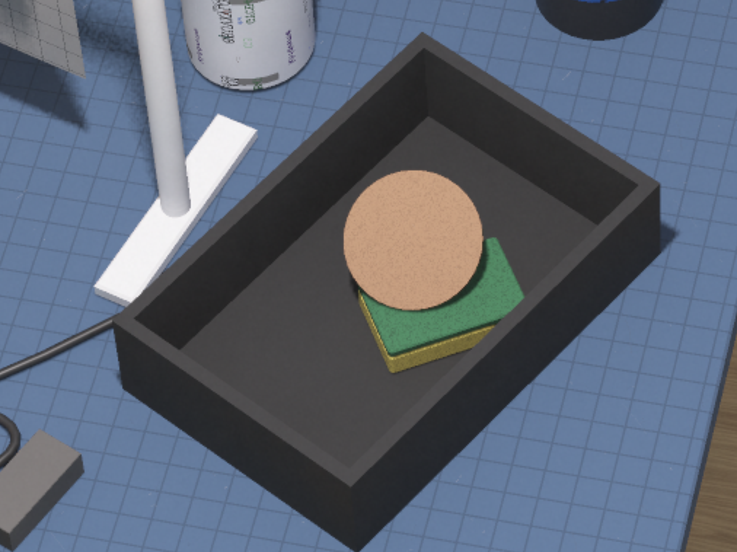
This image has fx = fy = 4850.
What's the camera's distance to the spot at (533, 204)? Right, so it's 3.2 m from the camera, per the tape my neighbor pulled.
3.2 m from the camera.
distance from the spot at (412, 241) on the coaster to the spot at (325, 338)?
I get 0.09 m.
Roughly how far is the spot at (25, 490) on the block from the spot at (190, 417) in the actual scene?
Straight line: 0.12 m.
